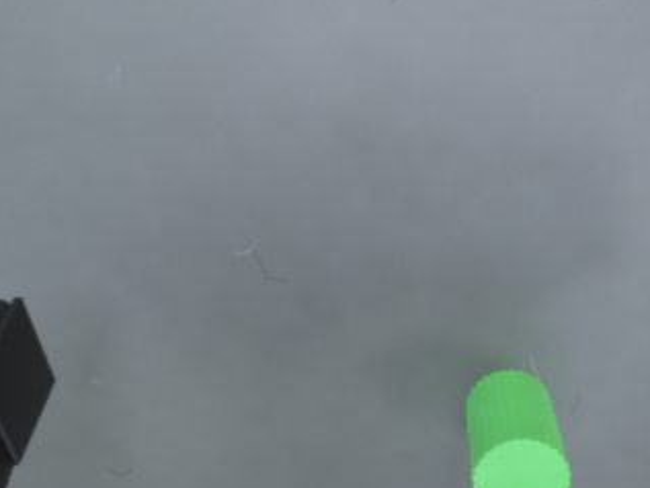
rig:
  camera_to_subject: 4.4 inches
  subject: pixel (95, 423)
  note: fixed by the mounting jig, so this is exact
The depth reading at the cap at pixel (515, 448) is 3.5 inches.
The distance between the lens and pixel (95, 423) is 4.4 inches.
